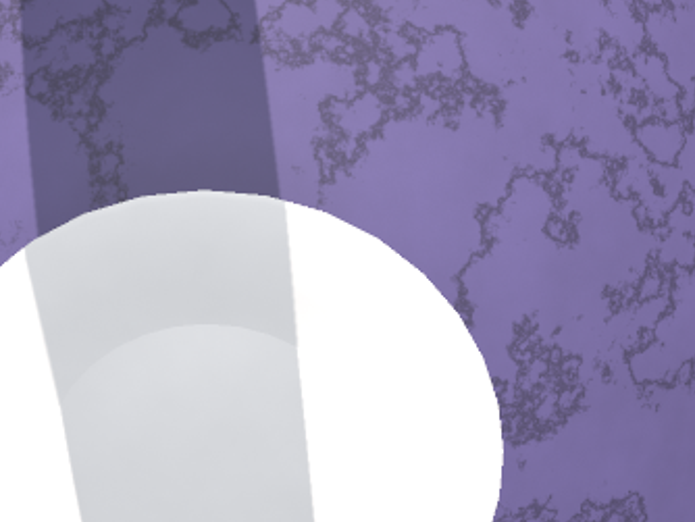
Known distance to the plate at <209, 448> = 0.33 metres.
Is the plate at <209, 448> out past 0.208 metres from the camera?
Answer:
Yes.
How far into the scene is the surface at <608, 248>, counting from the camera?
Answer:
The camera sees the surface at <608, 248> at a depth of 0.36 metres.
